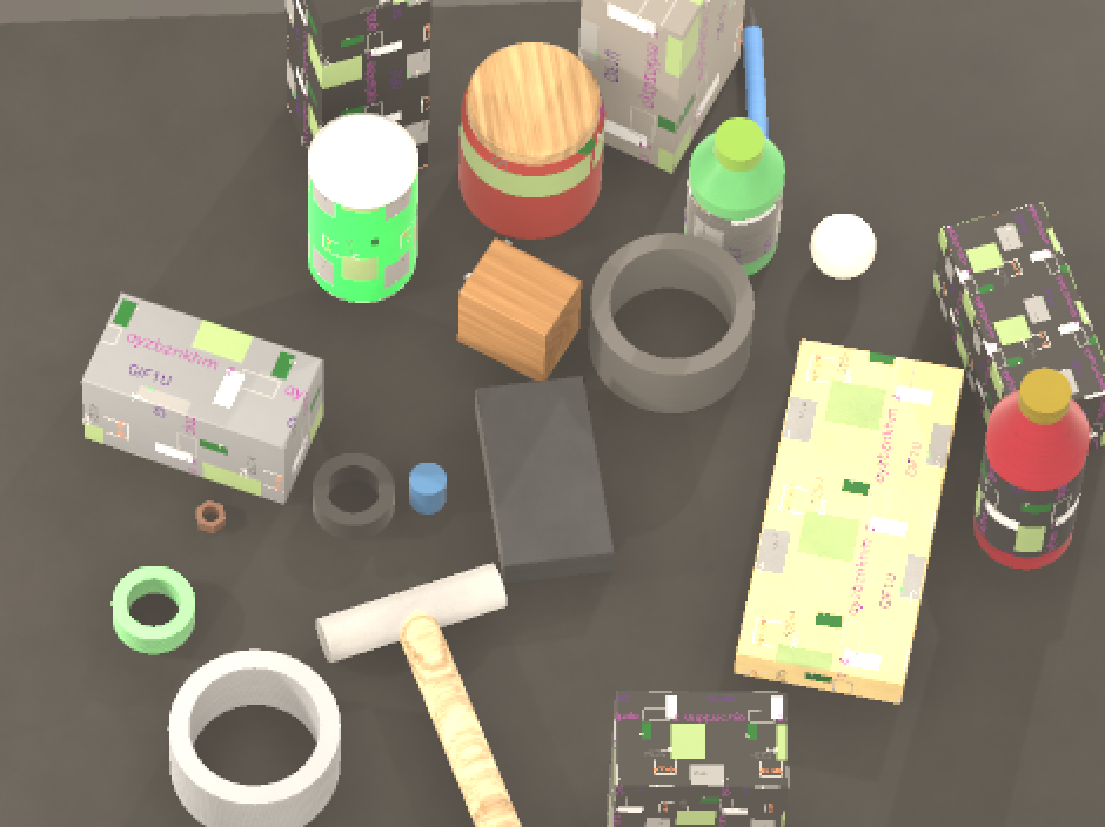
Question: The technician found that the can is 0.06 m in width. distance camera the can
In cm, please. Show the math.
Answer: Actual size: about 6.0 cm (as stated)
Edges: (309, 207), (417, 207)
Size in the image = 417 - 309 = 108 px
Focal length: about 7590 px
Depth = focal length * actual size / size in the image = 7590 * 6.0 / 108 = 421.7 cm
